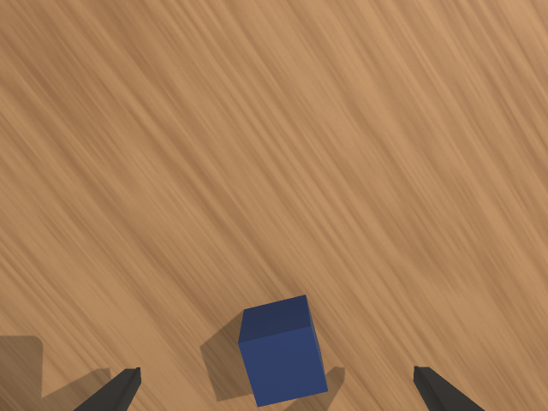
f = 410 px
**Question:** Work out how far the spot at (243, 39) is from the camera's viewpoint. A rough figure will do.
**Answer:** Approximately 12 cm.

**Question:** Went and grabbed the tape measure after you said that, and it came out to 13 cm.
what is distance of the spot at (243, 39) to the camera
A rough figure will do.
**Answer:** 13 cm.

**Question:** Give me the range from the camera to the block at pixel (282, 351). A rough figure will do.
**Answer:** Approximately 13 cm.

